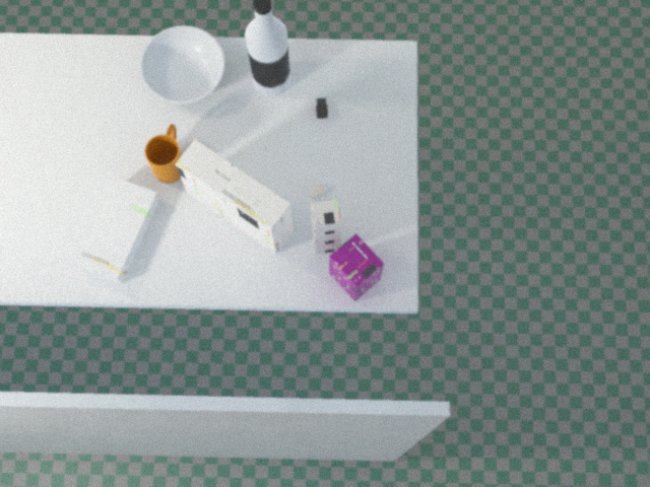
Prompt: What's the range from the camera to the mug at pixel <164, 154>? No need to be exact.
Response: 1.9 m

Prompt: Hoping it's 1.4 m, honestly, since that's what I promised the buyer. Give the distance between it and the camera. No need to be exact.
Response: 1.9 m

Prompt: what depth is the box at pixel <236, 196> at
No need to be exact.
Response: 1.7 m

